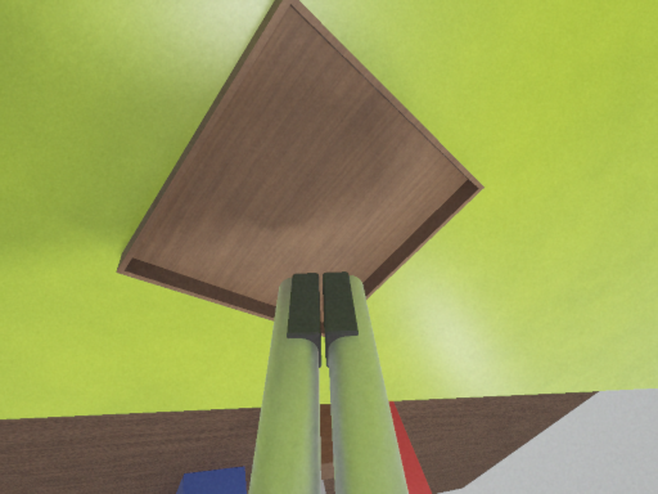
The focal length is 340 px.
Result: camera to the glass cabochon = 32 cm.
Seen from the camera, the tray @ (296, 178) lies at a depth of 14.4 cm.
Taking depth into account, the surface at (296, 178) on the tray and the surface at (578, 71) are 13.4 cm apart.
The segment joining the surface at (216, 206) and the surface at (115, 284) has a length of 6.4 cm.
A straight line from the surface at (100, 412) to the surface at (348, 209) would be 20.2 cm long.
